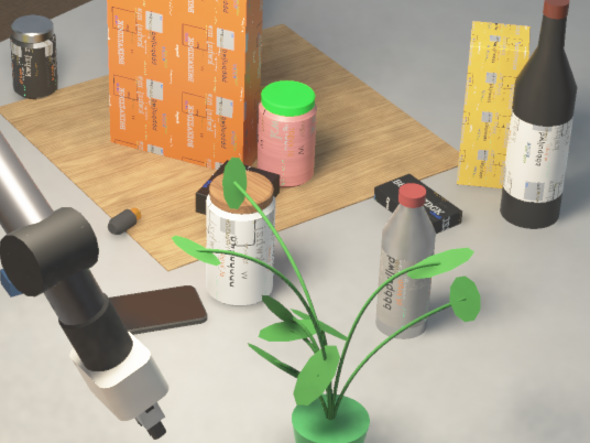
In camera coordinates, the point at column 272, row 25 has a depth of 275 centimetres.
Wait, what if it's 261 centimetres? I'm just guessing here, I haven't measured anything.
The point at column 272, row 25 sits 275 centimetres from the camera.
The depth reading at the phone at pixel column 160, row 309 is 216 centimetres.
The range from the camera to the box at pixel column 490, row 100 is 234 centimetres.
